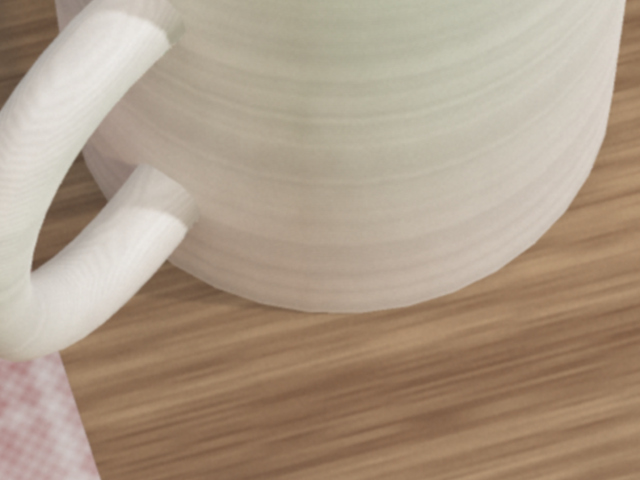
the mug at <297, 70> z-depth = 370 millimetres
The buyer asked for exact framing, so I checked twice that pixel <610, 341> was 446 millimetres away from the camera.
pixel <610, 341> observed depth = 446 millimetres
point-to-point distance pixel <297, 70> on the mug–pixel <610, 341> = 77 millimetres
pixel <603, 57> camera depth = 428 millimetres
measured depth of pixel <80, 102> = 381 millimetres
